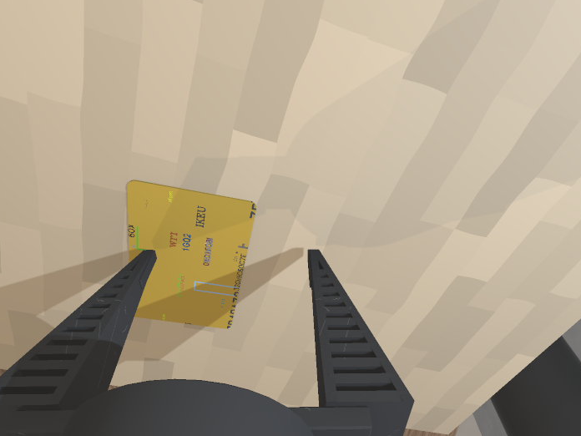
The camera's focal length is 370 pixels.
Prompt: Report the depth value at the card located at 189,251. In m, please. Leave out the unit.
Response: 0.176

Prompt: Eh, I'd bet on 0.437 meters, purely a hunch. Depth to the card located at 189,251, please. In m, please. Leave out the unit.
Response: 0.176

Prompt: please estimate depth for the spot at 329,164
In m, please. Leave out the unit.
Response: 0.152

